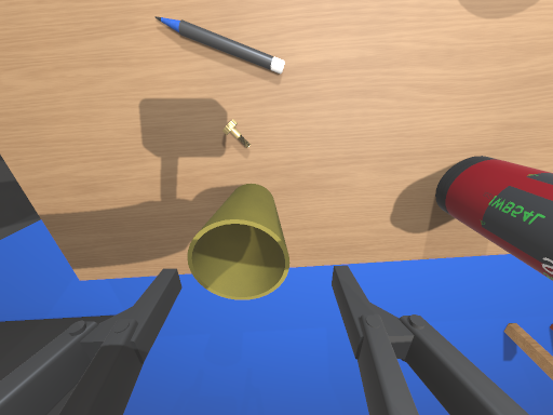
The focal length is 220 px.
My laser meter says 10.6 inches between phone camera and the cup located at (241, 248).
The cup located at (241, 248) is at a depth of 10.6 inches.
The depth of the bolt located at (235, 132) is 9.9 inches.
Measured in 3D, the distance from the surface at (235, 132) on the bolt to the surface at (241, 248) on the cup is 5.5 inches.
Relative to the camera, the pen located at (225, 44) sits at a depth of 8.5 inches.
